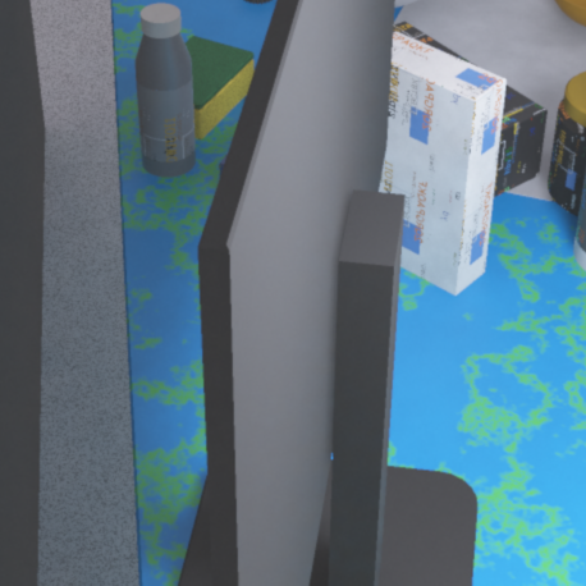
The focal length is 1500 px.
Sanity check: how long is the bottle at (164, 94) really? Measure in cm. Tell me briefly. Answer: Probably 14.1 cm.
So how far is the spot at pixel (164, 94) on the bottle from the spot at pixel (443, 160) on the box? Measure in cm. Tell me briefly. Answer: Roughly 24.3 cm in a straight line.
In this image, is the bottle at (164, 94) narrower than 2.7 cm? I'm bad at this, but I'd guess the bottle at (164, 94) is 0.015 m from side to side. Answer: No.
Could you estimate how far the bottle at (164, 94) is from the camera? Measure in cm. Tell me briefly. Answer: Around 114.8 cm.
